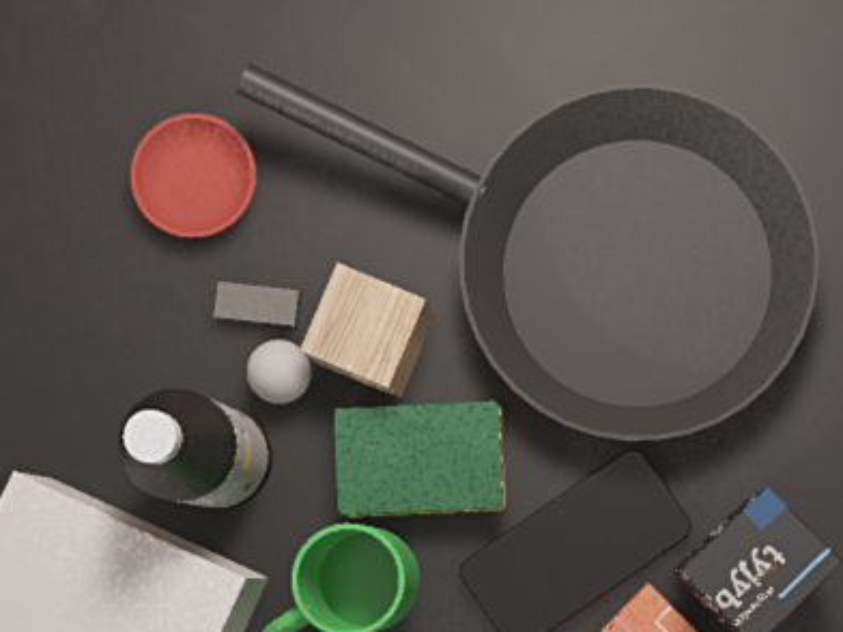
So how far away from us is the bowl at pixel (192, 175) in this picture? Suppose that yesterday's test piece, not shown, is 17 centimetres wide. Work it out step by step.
Actual size ≈ 8.4 cm
Edge pixels: (132, 175), (254, 175)
Apparent size = 254 − 132 = 122 px
Focal length ≈ 1570 px
Depth = focal length × actual size / apparent size = 1570 × 8.4 / 122 = 108.1 cm
